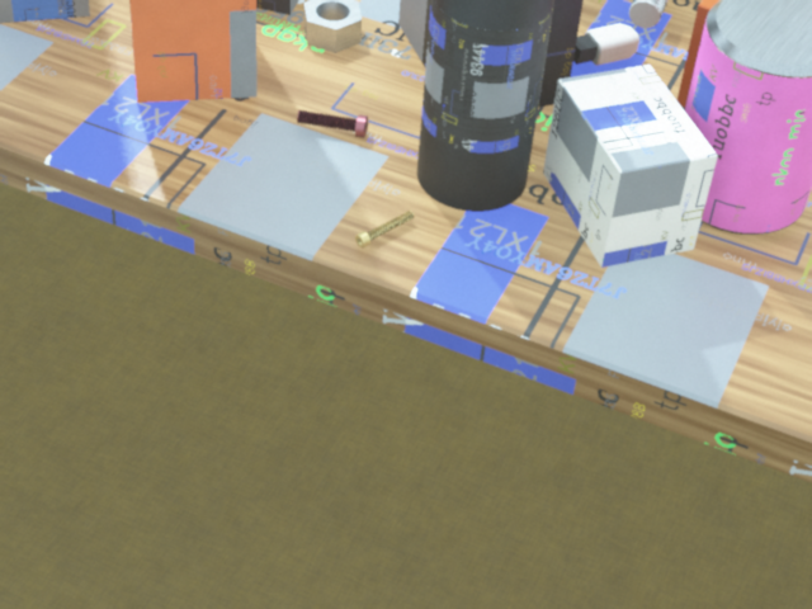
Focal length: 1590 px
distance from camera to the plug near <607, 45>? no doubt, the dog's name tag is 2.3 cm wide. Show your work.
True size ≈ 1.9 cm
Edge pixels: (601, 28), (609, 61)
Size in the image = √((609 − 601)² + (61 − 28)²) = 34 px
Distance from the camera = focal length × true size / size in the image = 1590 × 1.9 / 34 = 88.9 cm
